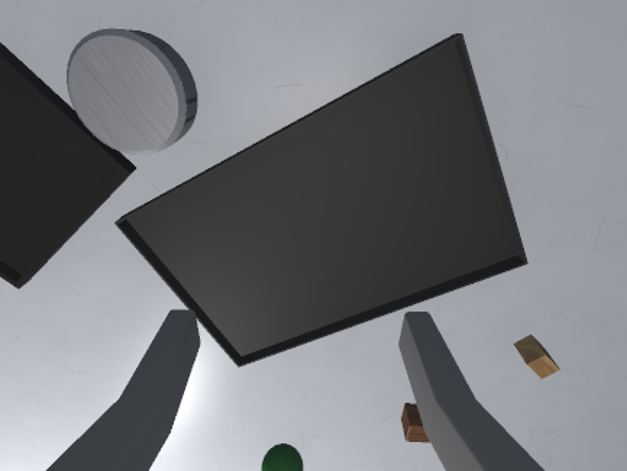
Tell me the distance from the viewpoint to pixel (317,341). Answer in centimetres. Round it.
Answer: 40
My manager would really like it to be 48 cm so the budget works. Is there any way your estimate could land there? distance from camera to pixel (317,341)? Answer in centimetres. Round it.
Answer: 40
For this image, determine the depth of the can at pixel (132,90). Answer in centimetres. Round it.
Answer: 24
